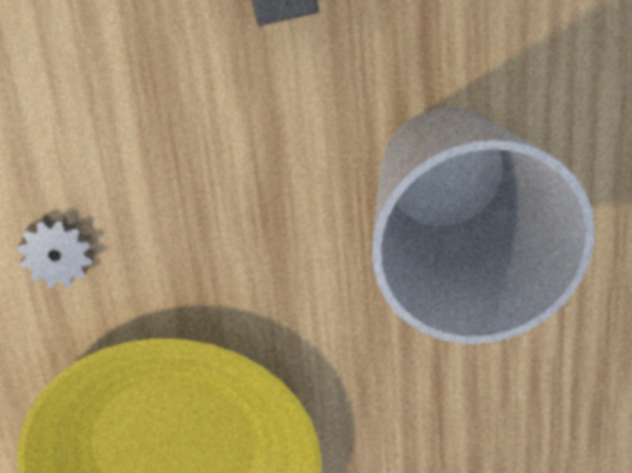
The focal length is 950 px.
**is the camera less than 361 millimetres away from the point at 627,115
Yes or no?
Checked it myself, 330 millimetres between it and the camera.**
Yes

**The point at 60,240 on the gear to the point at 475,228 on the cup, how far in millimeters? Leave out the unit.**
145

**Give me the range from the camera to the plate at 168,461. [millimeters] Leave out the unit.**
375

